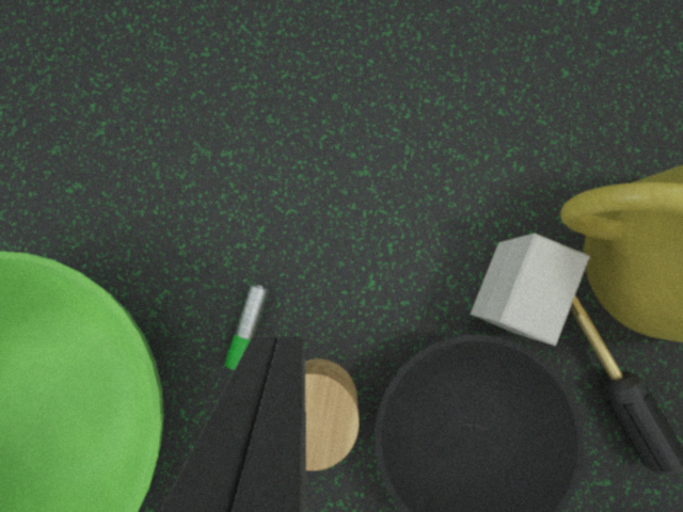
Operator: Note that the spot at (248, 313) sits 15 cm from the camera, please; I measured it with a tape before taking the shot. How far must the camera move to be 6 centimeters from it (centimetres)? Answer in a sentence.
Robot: That would be 9 centimeters.
